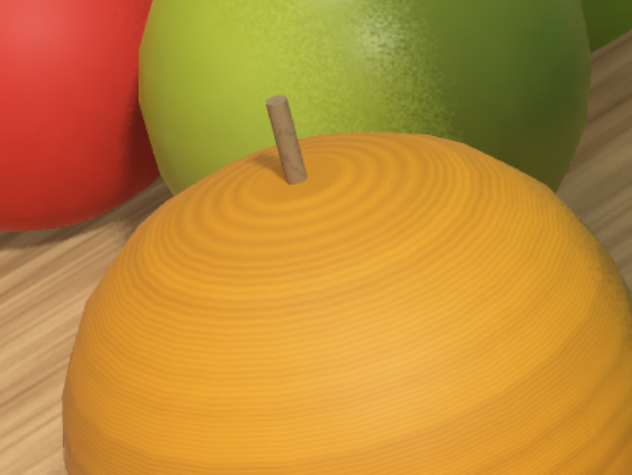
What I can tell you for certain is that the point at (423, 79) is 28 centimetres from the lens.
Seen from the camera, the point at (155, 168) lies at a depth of 34 centimetres.
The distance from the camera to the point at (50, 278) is 33 centimetres.
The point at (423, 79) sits 28 centimetres from the camera.
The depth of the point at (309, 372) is 21 centimetres.
